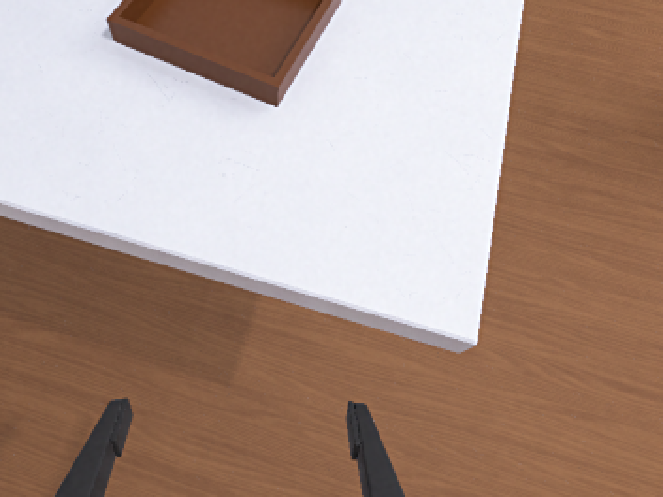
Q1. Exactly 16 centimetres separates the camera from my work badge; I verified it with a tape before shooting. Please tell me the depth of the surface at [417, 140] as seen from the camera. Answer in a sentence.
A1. It's roughly 34.9 centimetres from the lens.

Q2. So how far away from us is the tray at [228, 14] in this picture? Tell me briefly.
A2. Roughly 37.1 centimetres.

